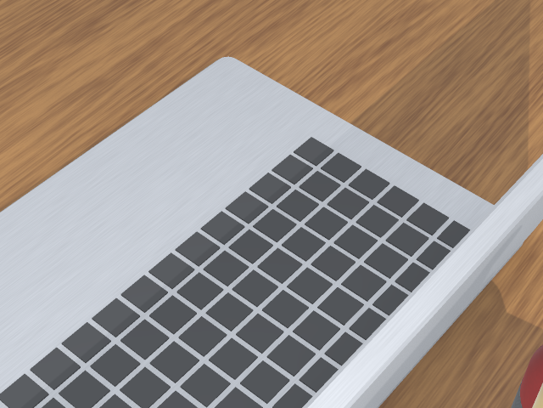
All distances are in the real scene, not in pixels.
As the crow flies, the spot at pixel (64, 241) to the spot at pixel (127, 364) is 0.083 meters.
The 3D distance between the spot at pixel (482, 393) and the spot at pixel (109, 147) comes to 0.238 meters.
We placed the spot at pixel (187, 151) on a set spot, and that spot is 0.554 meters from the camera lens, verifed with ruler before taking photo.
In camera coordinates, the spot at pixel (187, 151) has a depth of 0.554 meters.
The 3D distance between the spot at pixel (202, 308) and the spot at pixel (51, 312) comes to 0.071 meters.
